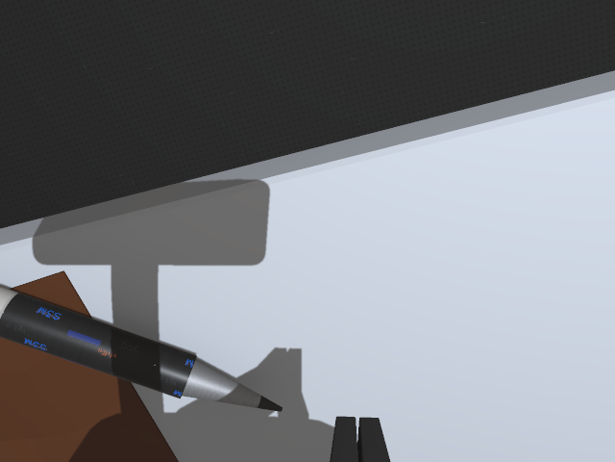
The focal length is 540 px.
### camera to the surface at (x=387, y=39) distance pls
29.2 in.

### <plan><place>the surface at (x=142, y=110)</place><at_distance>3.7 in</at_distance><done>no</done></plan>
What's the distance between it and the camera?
31.2 in.

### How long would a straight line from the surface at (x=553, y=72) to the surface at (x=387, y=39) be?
9.2 in.

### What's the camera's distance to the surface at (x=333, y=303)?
8.4 in.

